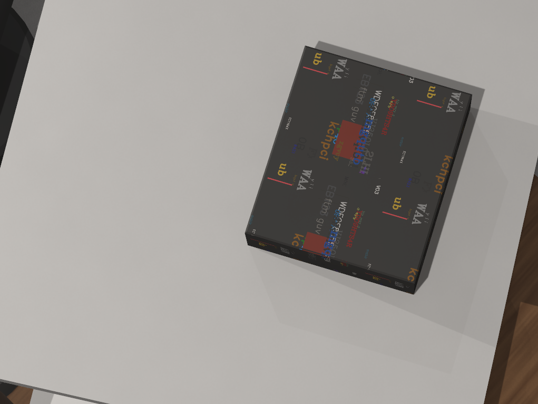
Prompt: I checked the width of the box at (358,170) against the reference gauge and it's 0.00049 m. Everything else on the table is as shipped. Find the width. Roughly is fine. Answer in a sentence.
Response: That 0.00049 m doesn't fit this picture. I'd estimate 0.08 m.

